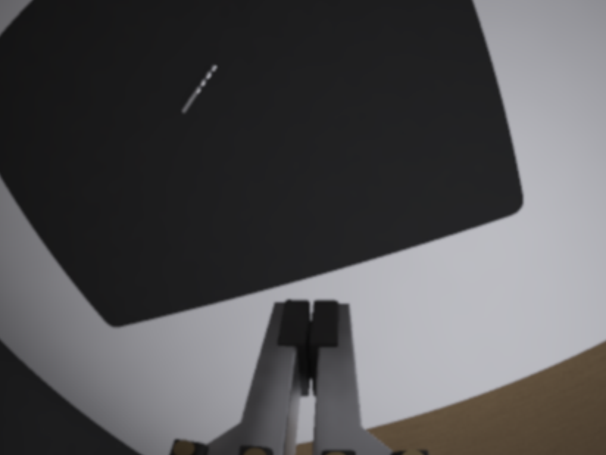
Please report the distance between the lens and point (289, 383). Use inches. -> 3.6
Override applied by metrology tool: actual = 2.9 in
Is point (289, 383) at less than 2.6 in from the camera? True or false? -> False.
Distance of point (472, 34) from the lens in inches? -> 9.2
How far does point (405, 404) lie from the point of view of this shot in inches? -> 18.2
